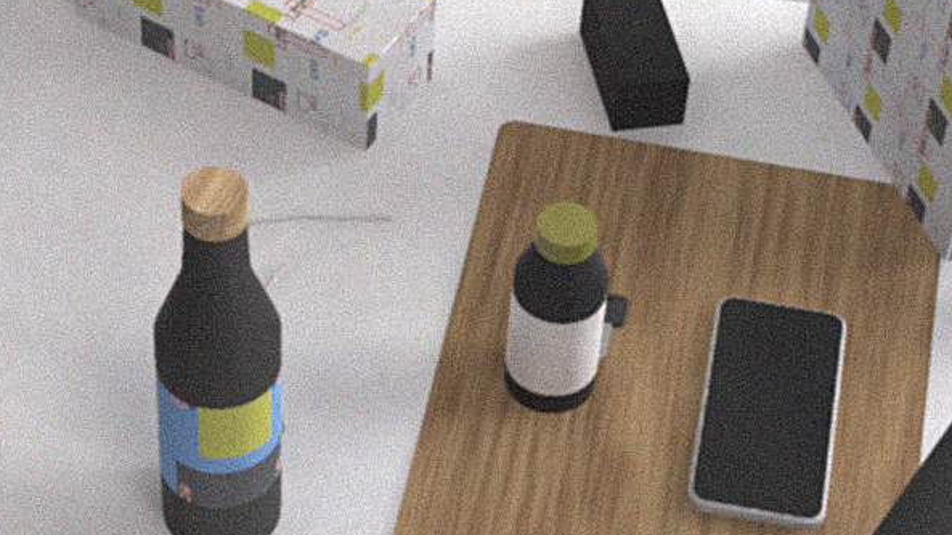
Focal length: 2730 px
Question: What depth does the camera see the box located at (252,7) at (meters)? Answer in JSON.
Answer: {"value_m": 1.52}

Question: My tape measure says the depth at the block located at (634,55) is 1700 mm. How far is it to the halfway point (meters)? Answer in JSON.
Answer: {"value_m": 0.85}

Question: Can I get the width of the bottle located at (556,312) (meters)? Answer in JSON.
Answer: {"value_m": 0.05}

